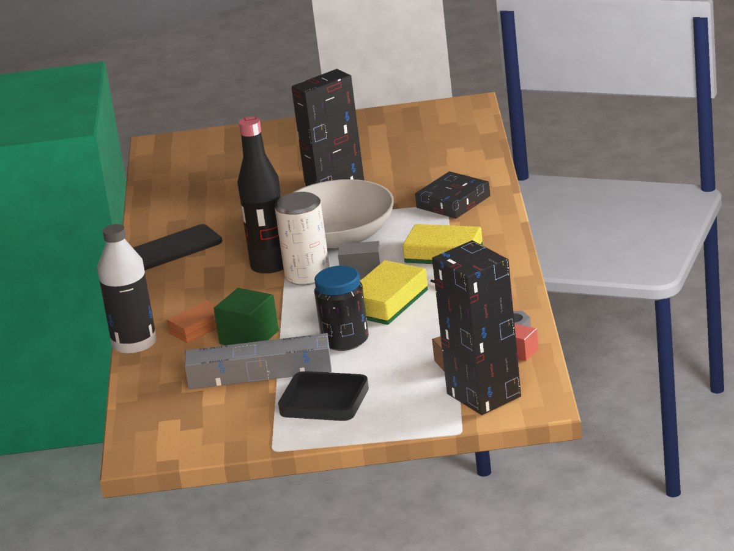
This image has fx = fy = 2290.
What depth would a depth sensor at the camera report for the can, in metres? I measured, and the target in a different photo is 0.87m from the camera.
3.25m
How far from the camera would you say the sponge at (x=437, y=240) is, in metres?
3.31m
